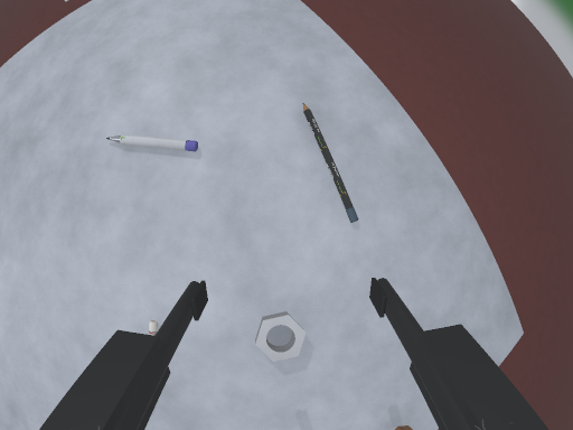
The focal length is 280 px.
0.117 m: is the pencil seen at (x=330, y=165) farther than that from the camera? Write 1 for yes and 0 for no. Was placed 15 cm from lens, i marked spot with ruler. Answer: 1
